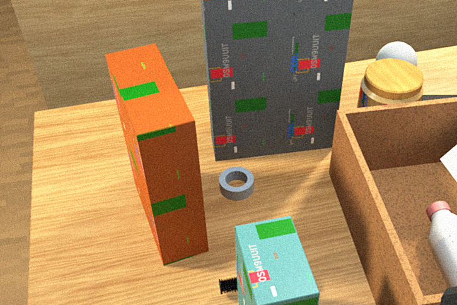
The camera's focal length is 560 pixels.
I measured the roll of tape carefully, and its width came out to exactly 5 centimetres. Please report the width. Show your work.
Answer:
Actual size = 5.0 cm (given)
So the width is 5.0 cm.
